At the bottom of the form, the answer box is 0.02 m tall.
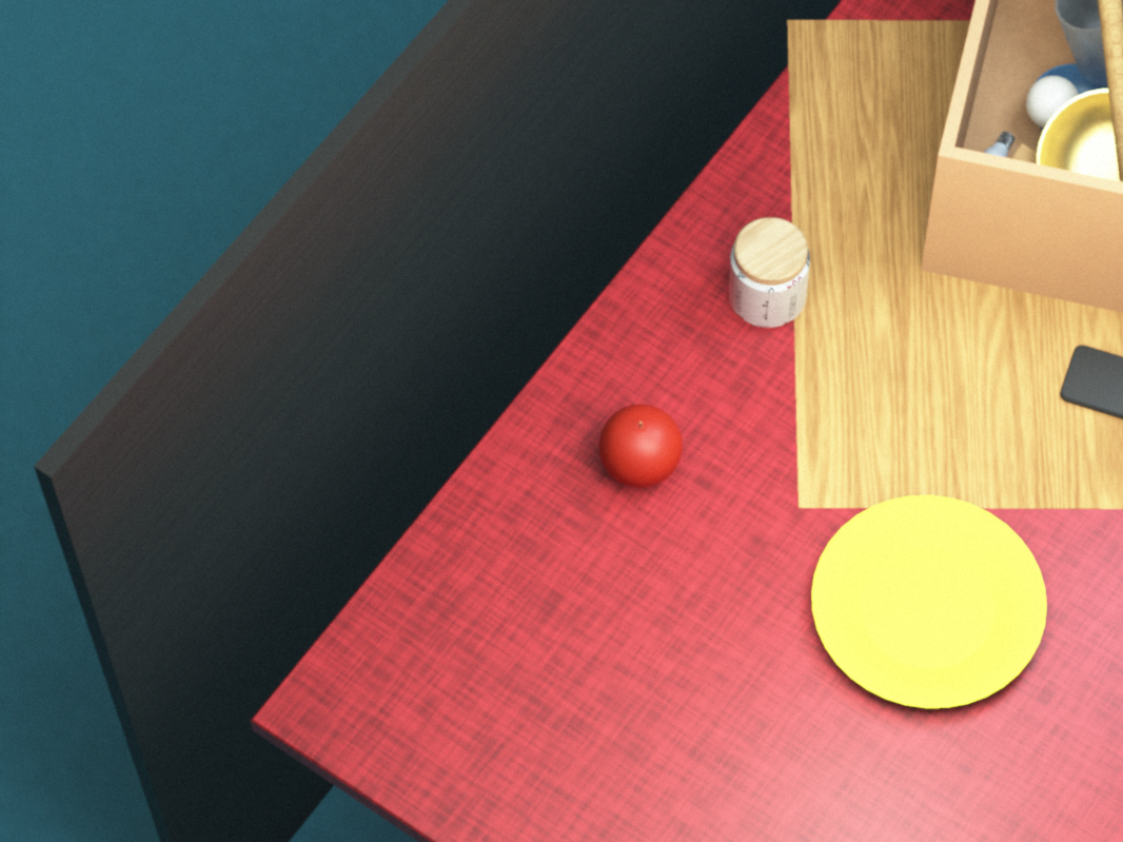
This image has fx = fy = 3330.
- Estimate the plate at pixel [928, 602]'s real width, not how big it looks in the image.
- Approx. 0.23 m.
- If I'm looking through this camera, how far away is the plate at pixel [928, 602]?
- Approx. 3.3 m.
